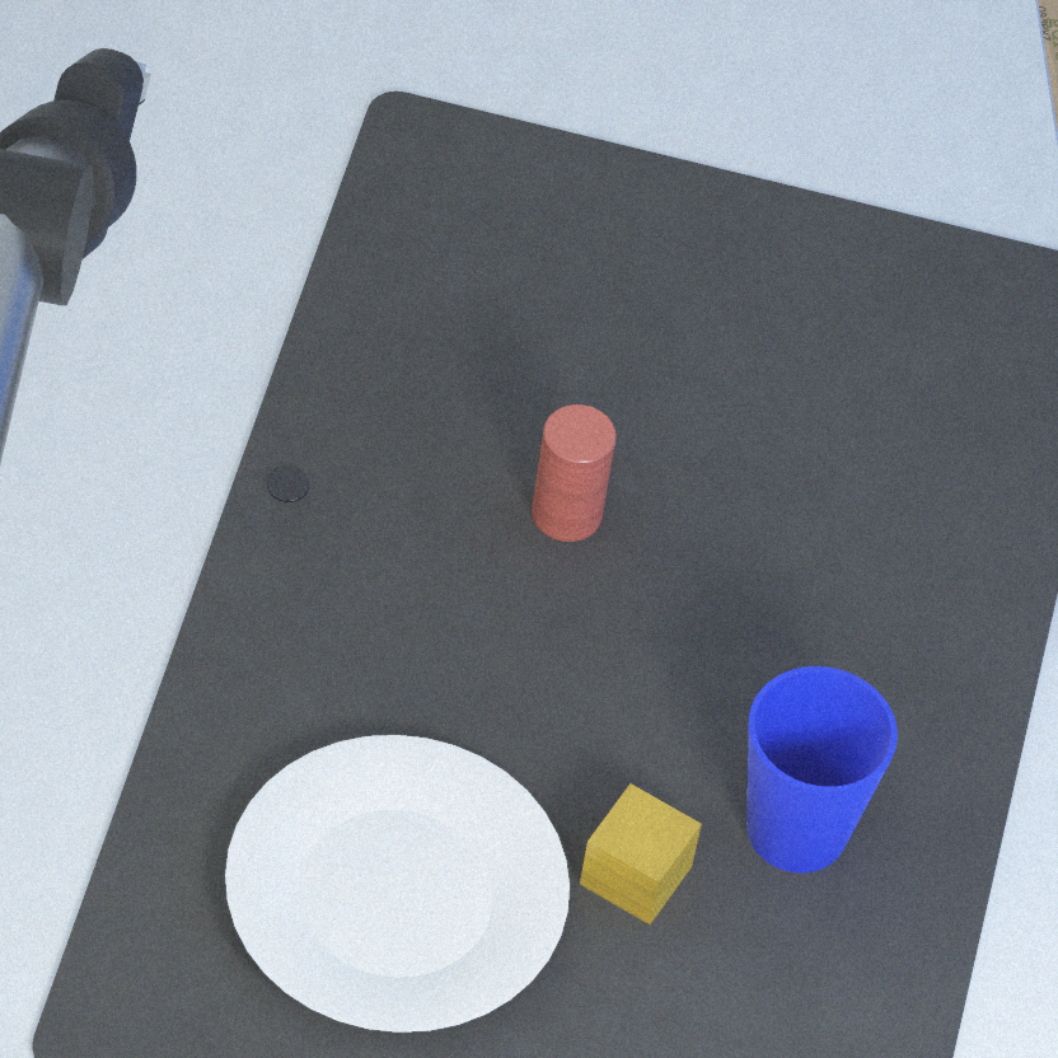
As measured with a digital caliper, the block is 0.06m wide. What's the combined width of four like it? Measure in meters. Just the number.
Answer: 0.24
